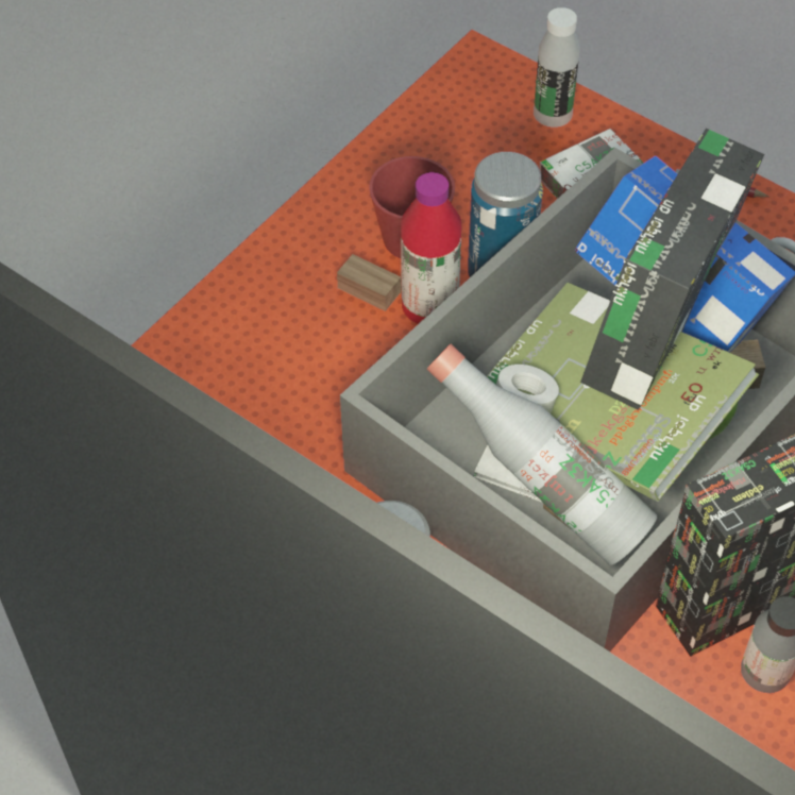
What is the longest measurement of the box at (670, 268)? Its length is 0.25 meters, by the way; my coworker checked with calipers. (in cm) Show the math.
Physical size ≈ 25.0 cm (as stated)
There's nothing to calculate: the length is 25.0 cm.
